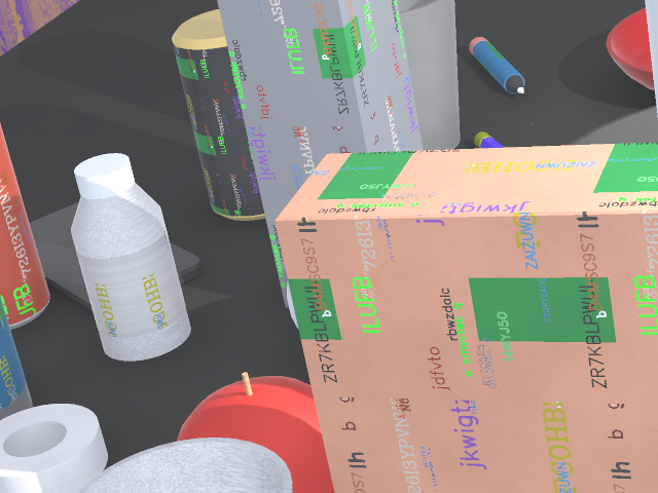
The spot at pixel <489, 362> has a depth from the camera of 59 cm.
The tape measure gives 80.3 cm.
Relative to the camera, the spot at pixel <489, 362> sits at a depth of 80.3 cm.
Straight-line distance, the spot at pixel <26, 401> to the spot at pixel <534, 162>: 53.7 cm.
